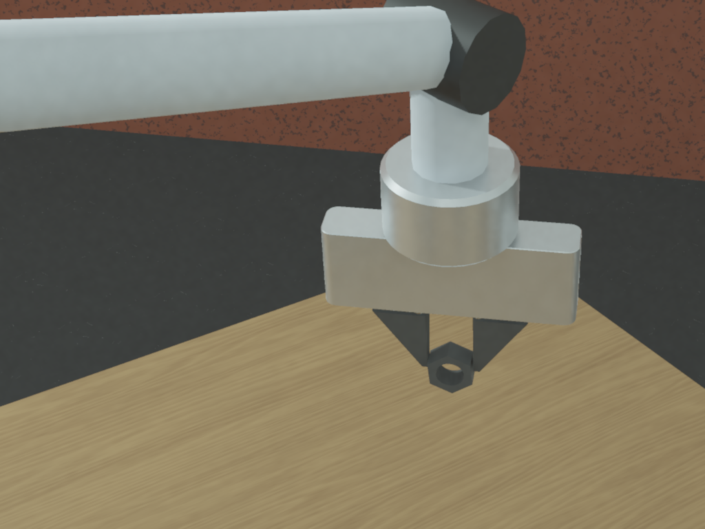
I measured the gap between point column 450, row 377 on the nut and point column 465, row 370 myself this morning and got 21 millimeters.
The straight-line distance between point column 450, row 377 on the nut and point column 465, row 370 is 21 millimeters.
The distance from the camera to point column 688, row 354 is 2888 millimeters.
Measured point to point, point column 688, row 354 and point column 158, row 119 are 1397 millimeters apart.
